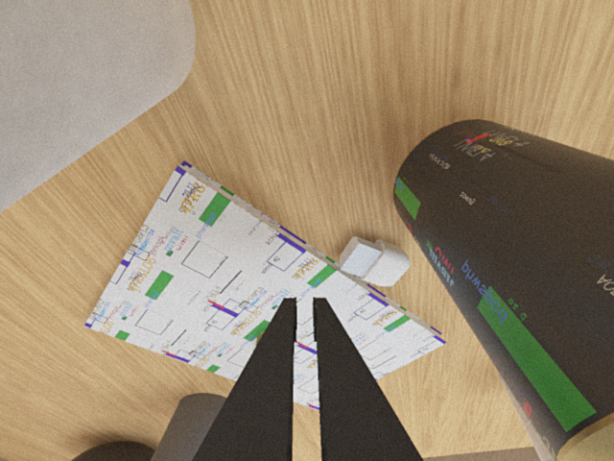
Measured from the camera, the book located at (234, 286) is 175 mm away.
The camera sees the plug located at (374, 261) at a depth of 159 mm.
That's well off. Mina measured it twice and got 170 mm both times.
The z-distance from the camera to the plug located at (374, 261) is 170 mm.
